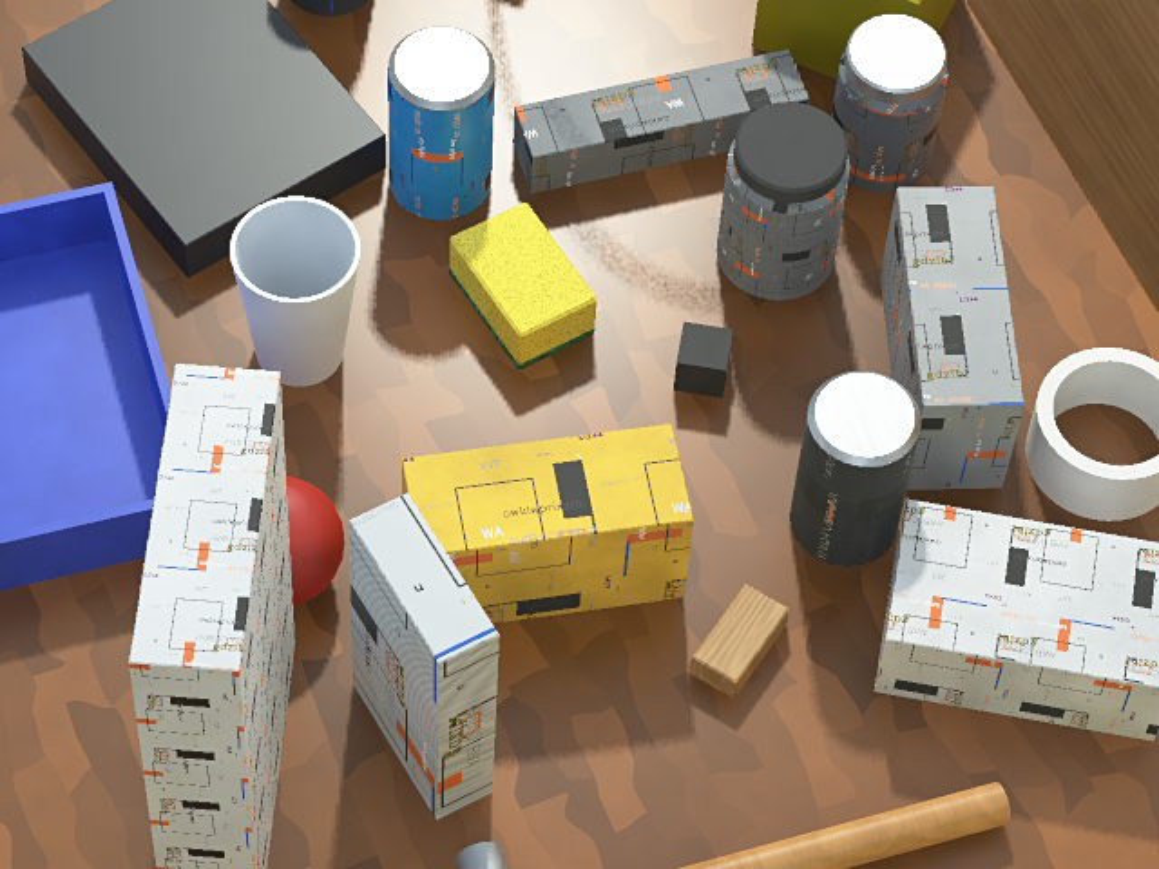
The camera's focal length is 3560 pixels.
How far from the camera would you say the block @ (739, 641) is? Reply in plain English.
Roughly 209 centimeters.
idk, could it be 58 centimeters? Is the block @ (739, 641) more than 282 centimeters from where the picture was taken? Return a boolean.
False
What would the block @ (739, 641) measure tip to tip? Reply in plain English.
Roughly 6 centimeters.
